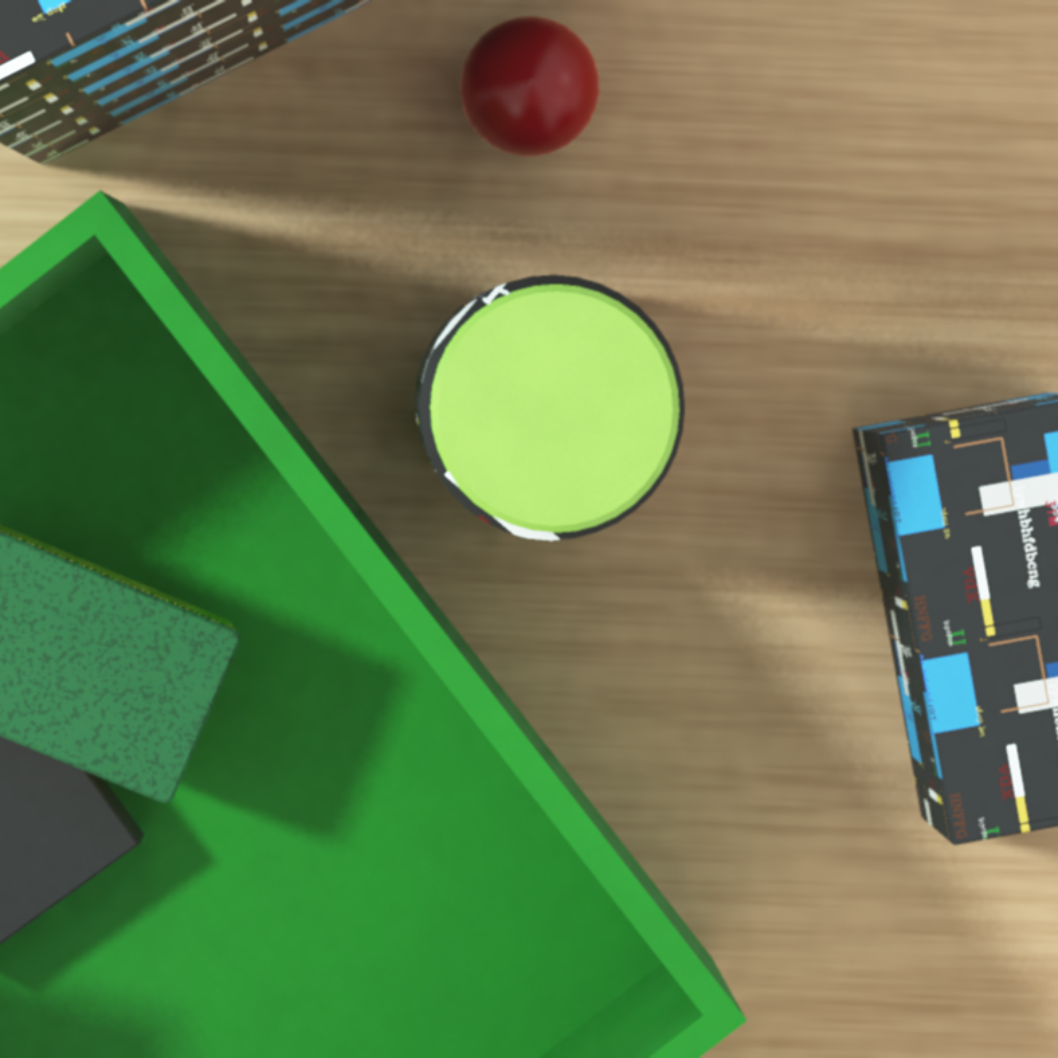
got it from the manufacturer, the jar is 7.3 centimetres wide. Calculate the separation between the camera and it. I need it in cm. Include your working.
True size ≈ 7.3 cm, as given
Opposite edges: (431, 462), (671, 352)
Size in the image = √((671 - 431)² + (462 - 352)²) = 264 px
Focal length ≈ 4140 px
Distance = focal length · true size / size in the image = 4140 · 7.3 / 264 = 114.5 cm
